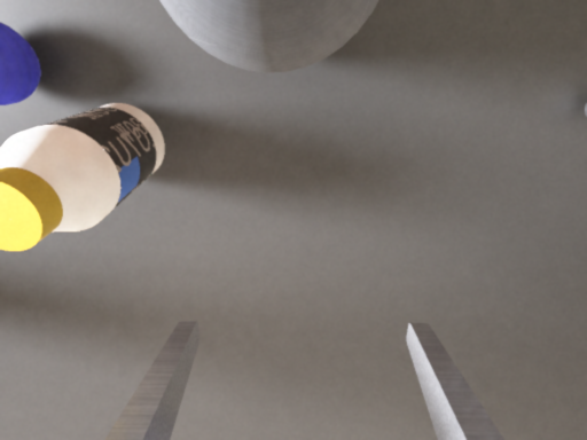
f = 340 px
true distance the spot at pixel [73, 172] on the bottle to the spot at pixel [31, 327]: 0.234 meters.
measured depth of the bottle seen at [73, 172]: 0.142 meters.
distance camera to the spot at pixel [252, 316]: 0.288 meters.
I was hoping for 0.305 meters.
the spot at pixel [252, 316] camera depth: 0.288 meters.
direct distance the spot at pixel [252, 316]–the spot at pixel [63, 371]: 0.196 meters.
